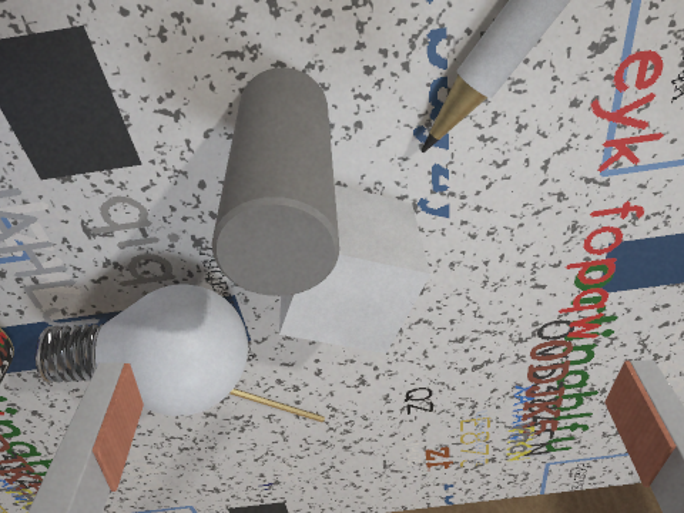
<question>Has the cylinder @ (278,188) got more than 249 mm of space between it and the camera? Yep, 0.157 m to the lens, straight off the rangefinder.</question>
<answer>No</answer>
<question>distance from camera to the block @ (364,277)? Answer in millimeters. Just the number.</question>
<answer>233</answer>
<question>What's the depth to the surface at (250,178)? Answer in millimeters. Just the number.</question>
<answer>163</answer>
